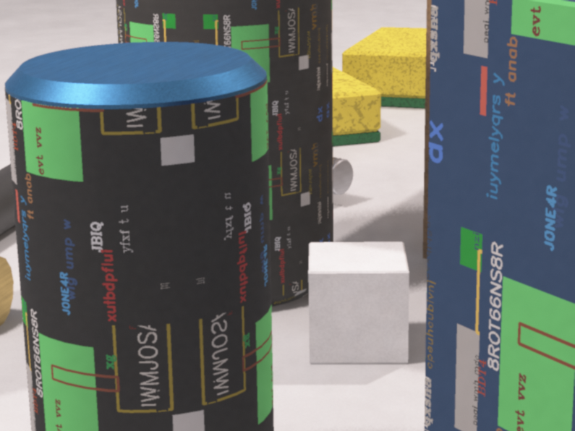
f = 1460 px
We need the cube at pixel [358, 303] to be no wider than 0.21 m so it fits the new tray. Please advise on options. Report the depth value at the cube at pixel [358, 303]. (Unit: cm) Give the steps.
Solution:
Physical size ~ 3.3 cm
Endpoints: (309, 302), (408, 302)
Size in pixels = 408 - 309 = 99 px
Distance from the camera = focal length * physical size / size in pixels = 1460 * 3.3 / 99 = 48.7 cm
